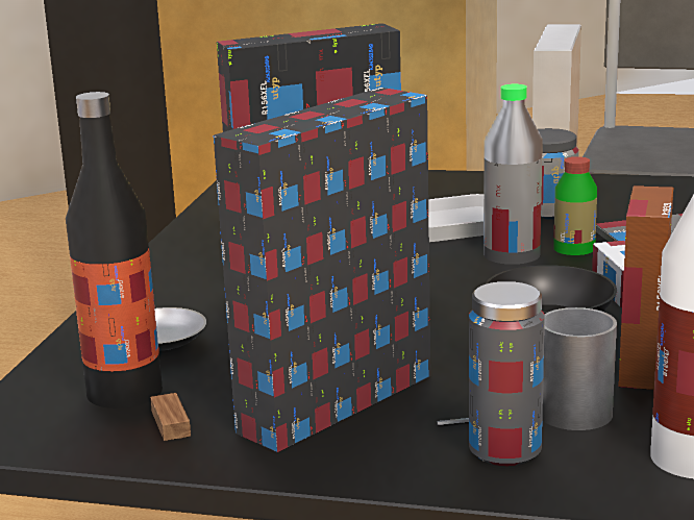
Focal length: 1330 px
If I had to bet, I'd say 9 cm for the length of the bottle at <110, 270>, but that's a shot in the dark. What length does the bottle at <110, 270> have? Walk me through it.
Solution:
Depth ≈ 125.7 cm
Edge pixels: (93, 92), (124, 407)
Apparent span = √((124 - 93)² + (407 - 92)²) = 317 px
Actual span = depth · apparent span / focal length = 125.7 · 317 / 1330 = 30.0 cm
